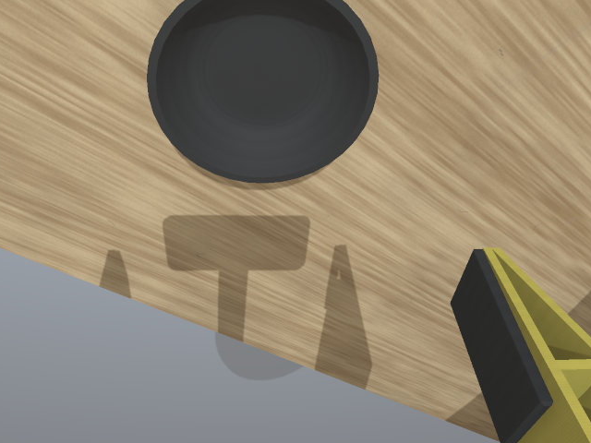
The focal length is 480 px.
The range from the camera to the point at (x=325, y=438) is 239.8 cm.
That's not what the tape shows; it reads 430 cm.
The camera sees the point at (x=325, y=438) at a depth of 430 cm.
